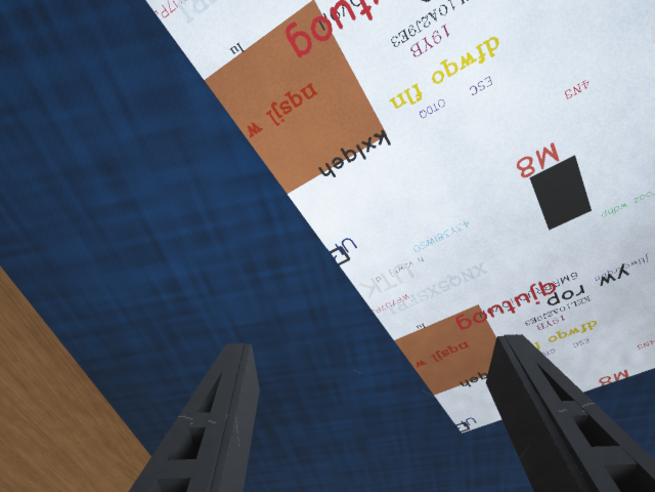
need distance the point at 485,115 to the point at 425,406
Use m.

0.141 m

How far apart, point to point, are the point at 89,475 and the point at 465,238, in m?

1.868 m

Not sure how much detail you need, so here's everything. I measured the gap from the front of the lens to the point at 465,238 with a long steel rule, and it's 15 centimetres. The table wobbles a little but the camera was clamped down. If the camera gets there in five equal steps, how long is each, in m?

0.03 m

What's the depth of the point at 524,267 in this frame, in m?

0.157 m

